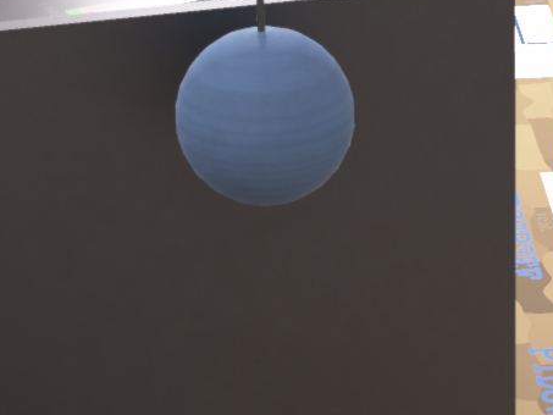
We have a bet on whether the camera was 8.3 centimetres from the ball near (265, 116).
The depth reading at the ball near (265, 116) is 73.9 centimetres.
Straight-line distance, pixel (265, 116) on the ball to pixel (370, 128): 7.2 centimetres.
